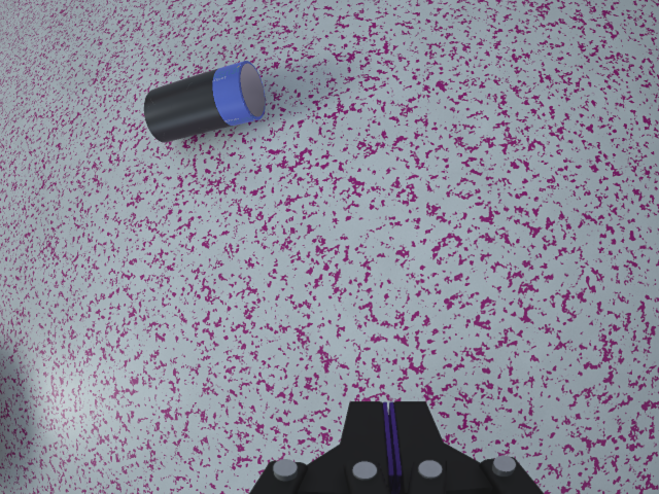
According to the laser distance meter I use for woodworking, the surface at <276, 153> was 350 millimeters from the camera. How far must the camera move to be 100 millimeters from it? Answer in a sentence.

That comes to 250 millimeters.

